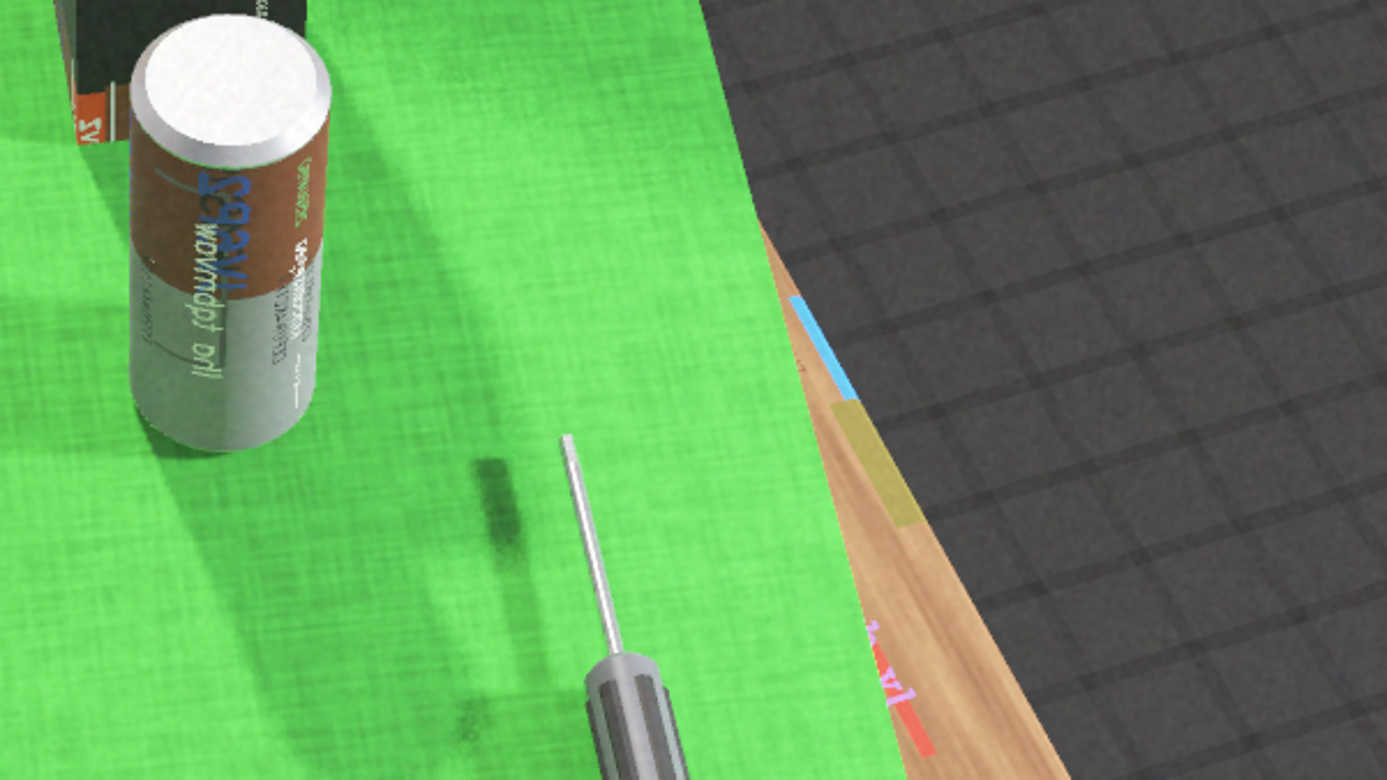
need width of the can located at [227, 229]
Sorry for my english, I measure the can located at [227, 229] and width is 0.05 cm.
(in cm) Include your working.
0.05 cm can't be right, so I'll go by the picture.
Distance ~ 122.8 cm
Endpoints: (130, 233), (321, 233)
Size in pixels = 321 - 130 = 191 px
Focal length ~ 4570 px
Actual size = distance * size in pixels / focal length = 122.8 * 191 / 4570 = 5.1 cm
